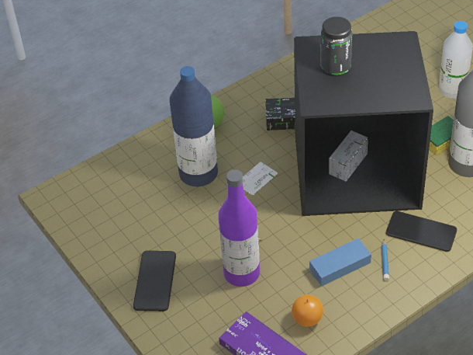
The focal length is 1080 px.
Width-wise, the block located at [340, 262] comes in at 6 cm.
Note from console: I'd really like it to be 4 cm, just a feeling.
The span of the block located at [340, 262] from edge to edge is 6 cm.
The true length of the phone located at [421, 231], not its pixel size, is 14 cm.
